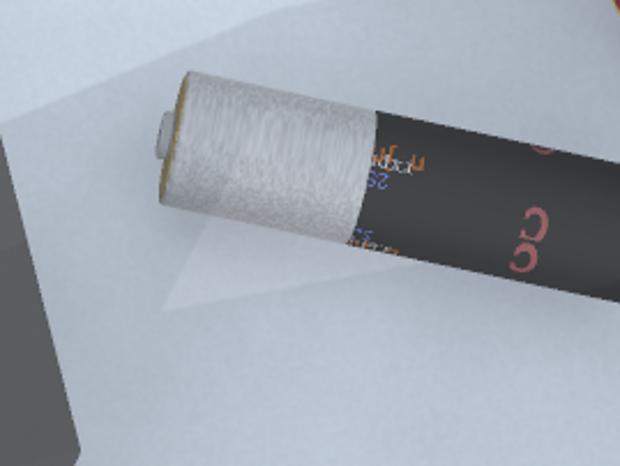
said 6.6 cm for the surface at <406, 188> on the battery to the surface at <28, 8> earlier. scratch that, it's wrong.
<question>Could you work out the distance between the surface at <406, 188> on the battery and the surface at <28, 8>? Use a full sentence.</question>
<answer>The Euclidean distance from the surface at <406, 188> on the battery to the surface at <28, 8> measures 4.6 cm.</answer>
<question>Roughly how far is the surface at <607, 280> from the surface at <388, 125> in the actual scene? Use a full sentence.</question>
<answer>Between the surface at <607, 280> and the surface at <388, 125>, the distance is 2.8 cm.</answer>
